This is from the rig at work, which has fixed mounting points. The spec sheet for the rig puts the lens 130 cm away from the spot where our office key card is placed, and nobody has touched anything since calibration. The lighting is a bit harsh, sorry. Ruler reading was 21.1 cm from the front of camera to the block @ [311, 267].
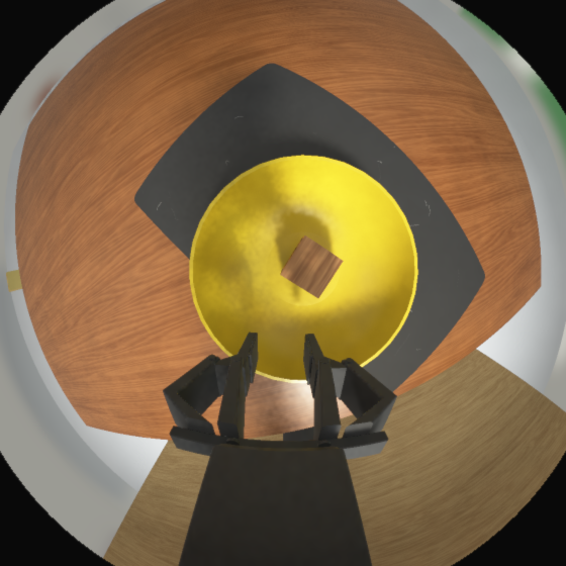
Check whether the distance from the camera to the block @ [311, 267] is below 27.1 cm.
yes
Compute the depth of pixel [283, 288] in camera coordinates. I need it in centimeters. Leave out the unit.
26.5
